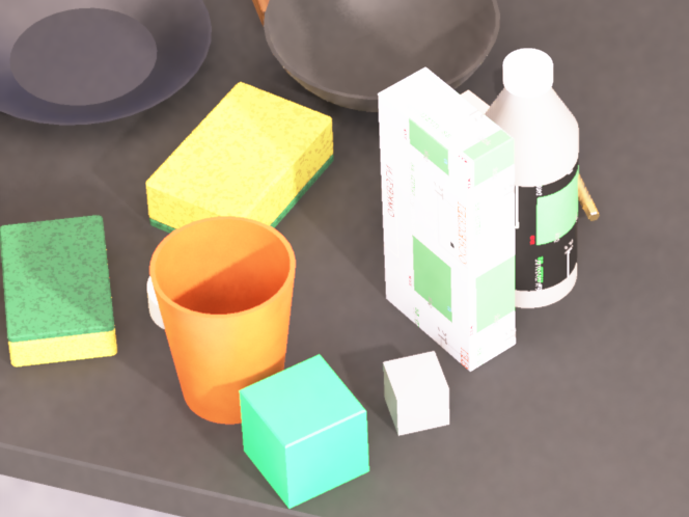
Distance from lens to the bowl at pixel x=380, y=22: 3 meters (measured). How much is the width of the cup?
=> About 0.09 meters
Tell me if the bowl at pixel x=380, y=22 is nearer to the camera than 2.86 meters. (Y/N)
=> N
